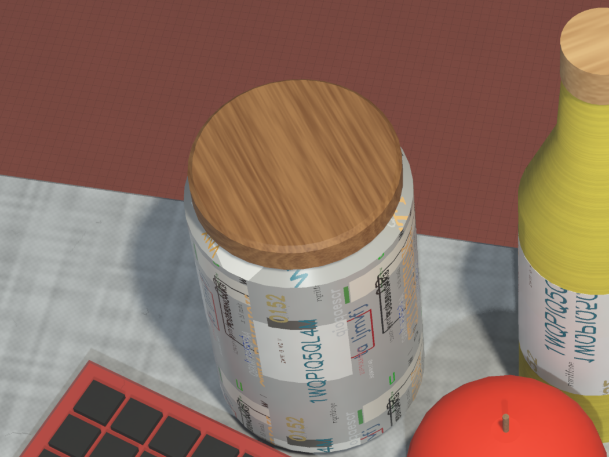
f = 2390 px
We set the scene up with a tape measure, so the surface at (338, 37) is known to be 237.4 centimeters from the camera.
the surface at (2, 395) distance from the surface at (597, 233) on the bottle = 31.6 centimeters
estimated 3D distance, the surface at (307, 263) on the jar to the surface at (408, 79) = 139.3 centimeters
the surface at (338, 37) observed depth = 237.4 centimeters
